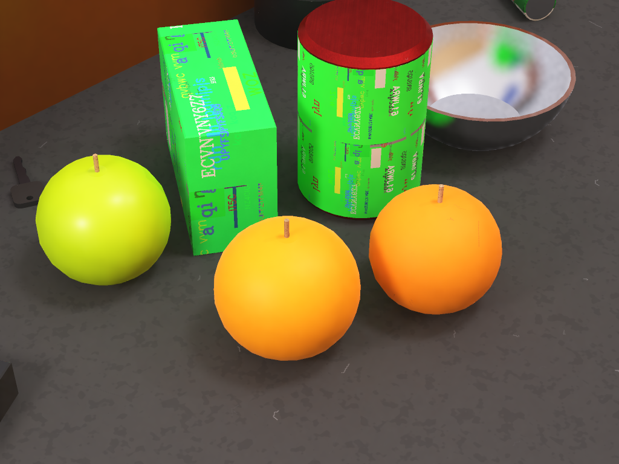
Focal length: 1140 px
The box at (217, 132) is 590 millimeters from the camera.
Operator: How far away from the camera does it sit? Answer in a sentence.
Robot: You said it's 590 millimeters.
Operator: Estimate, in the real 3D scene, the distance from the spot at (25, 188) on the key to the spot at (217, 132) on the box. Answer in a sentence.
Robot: I get 154 millimeters.
